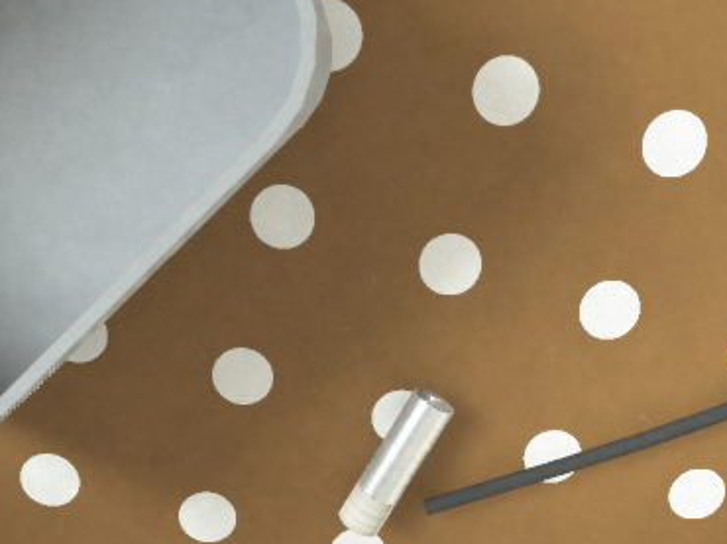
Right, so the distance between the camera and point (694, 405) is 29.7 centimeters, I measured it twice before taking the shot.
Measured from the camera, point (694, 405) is 29.7 centimeters away.
